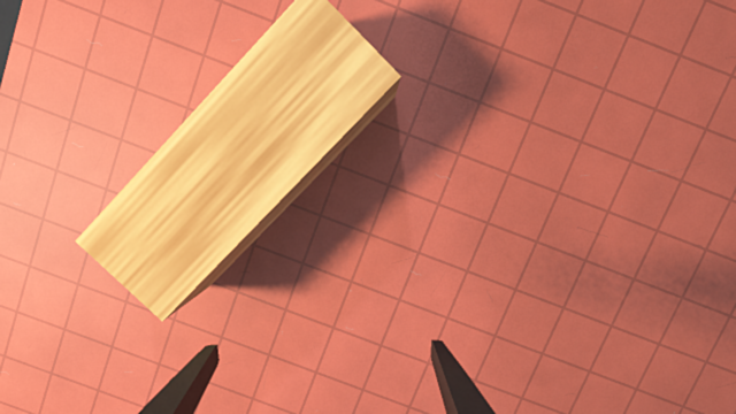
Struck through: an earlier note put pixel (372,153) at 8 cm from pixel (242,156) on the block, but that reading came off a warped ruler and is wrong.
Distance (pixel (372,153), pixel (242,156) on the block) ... 7.4 cm.
